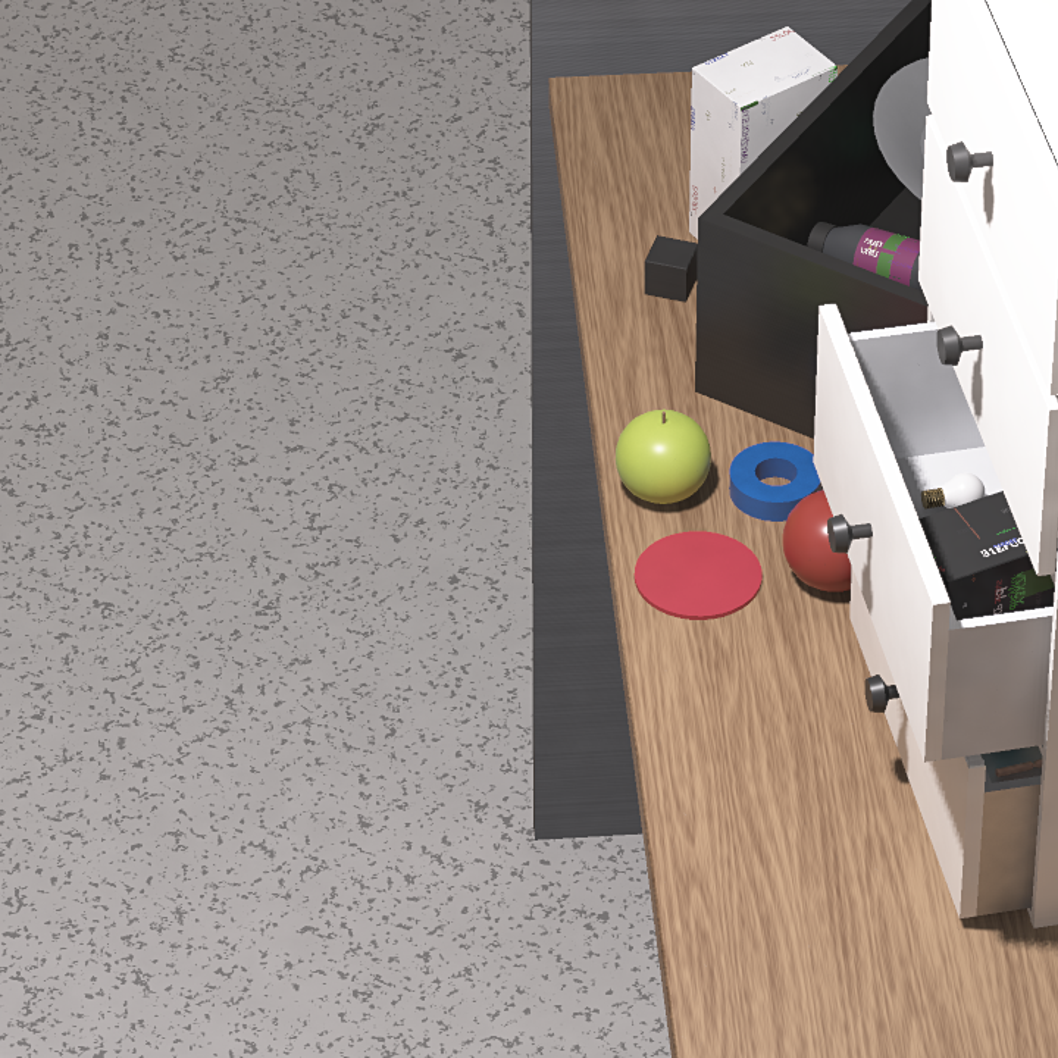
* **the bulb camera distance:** 4.27 metres
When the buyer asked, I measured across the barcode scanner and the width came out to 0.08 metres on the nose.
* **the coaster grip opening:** 0.09 metres
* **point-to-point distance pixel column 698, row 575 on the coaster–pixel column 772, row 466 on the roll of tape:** 0.13 metres
